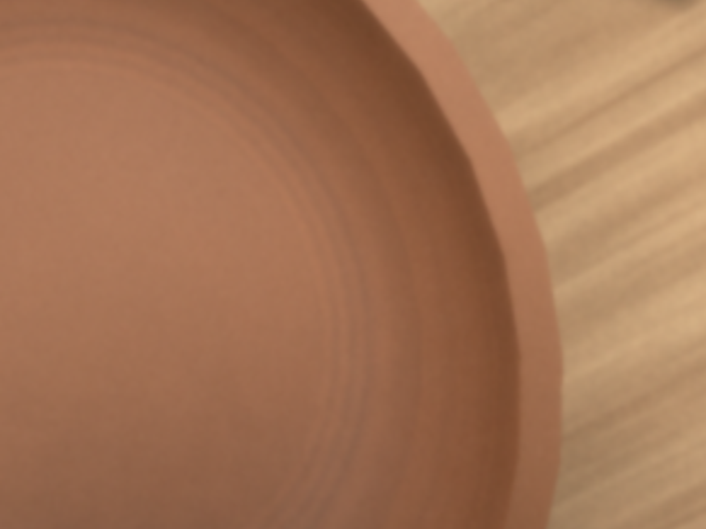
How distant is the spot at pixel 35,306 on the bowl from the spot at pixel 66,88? Approx. 0.8 in.
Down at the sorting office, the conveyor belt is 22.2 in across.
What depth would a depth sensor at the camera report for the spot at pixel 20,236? Approx. 4.7 in.
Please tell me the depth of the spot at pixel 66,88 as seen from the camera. Approx. 4.5 in.
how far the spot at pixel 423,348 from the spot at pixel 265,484 Approx. 0.8 in.
